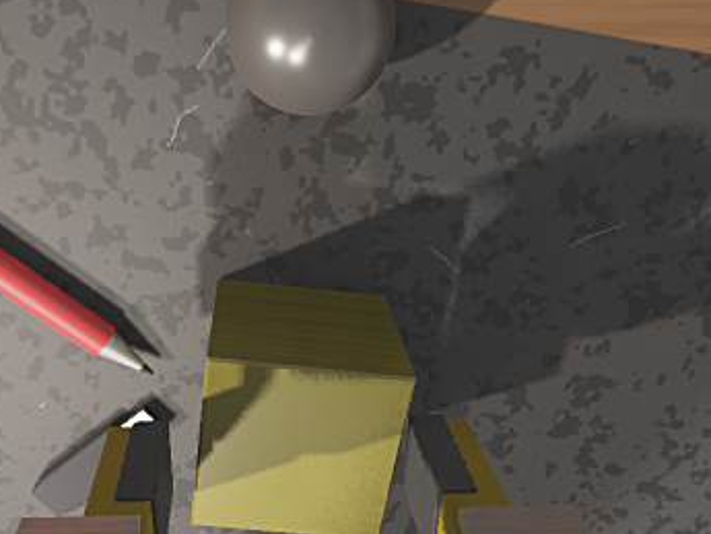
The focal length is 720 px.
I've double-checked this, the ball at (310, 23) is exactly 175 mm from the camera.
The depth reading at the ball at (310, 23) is 175 mm.
